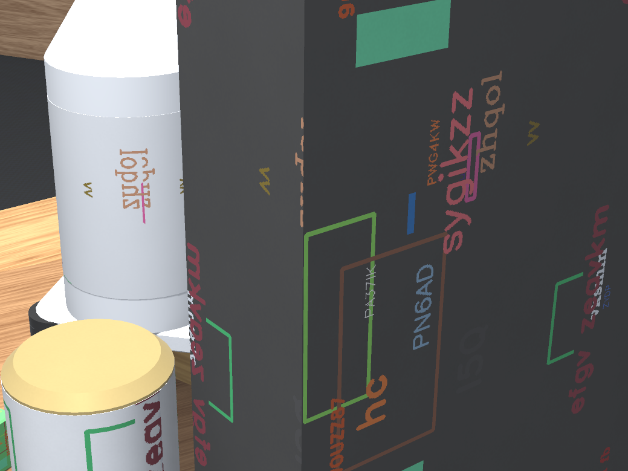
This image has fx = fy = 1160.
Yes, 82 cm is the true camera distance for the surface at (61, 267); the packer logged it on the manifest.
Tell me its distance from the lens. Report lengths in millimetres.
The depth is 820 mm.
